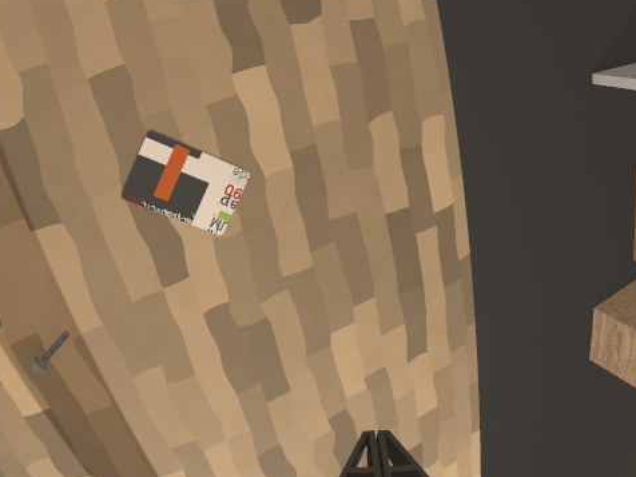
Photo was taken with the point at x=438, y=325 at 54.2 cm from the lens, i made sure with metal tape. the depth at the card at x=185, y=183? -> Around 38.7 cm
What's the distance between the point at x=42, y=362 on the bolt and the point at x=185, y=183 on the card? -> Around 17.9 cm
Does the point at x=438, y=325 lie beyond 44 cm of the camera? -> Yep
